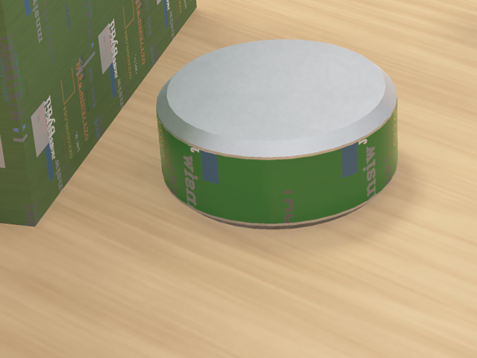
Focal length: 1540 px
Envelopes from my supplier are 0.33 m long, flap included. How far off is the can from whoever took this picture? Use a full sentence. The camera sees the can at a depth of 0.513 m.
